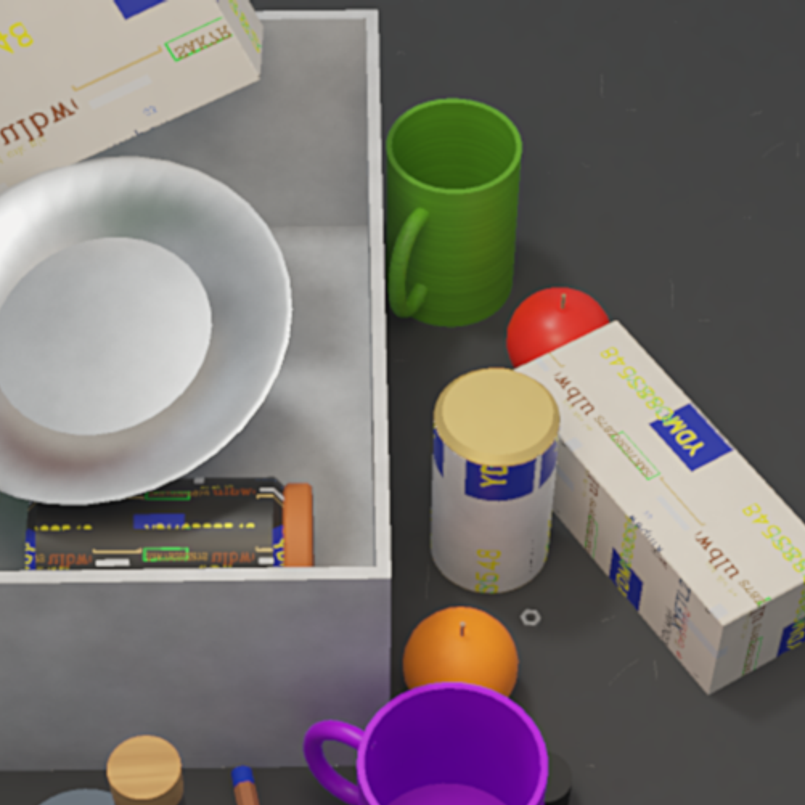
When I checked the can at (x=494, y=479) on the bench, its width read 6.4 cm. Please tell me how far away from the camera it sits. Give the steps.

True span = 6.4 cm, as given
Edges: (432, 478), (553, 482)
Apparent span = √((553 − 432)² + (482 − 478)²) = 121 px
Focal length ≈ 2270 px
Distance from the camera = focal length × true span / apparent span = 2270 × 6.4 / 121 = 120.1 cm
